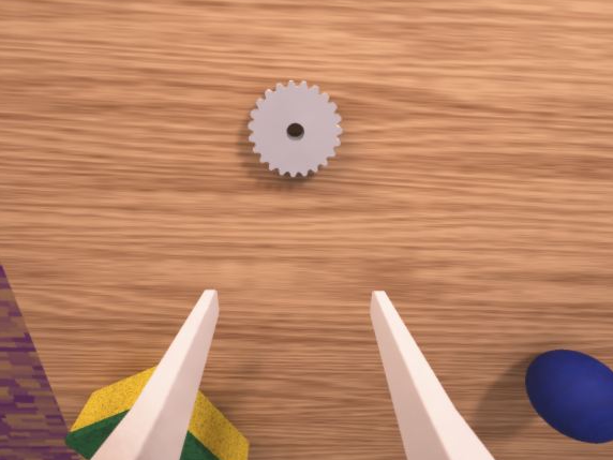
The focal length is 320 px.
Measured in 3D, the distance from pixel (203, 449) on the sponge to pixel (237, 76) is 24 cm.
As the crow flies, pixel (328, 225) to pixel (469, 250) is 9 cm.
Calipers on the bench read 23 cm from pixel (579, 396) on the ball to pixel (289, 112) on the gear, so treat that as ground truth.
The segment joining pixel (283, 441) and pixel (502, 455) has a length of 19 cm.
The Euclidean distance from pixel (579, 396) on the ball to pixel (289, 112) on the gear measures 23 cm.
